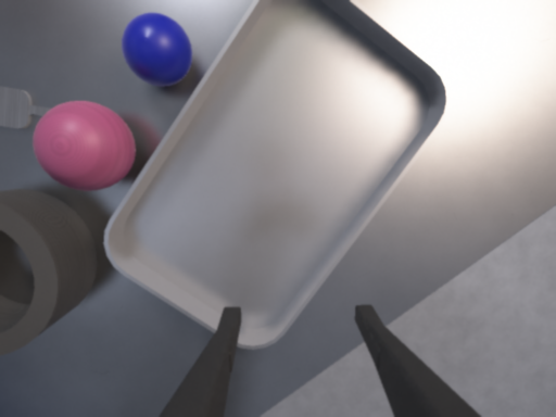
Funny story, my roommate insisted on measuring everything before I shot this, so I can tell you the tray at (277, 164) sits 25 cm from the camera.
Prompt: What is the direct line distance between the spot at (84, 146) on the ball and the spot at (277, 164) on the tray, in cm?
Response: It comes to 12.6 cm.

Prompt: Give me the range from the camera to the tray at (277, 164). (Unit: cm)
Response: It's 25 cm, as stated.

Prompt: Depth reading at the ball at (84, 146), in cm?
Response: 19.4 cm.

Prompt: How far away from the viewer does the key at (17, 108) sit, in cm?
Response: Depth: 23.9 cm.

